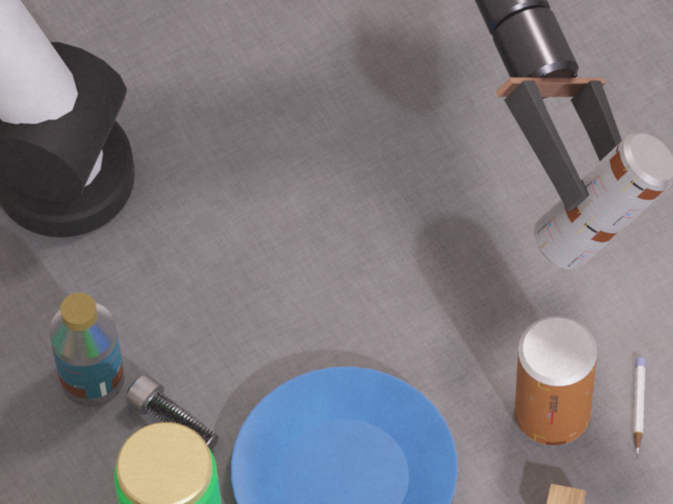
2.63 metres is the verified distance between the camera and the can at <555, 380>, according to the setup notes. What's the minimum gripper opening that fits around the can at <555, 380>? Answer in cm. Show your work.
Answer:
Distance = 263.0 cm (from the question)
Edges: (516, 376), (593, 384)
Size in pixels = sqrt((593 - 516)^2 + (384 - 376)^2) = 77 px
Focal length ≈ 3130 px
Physical size = distance * size in pixels / focal length = 263.0 * 77 / 3130 = 6.5 cm
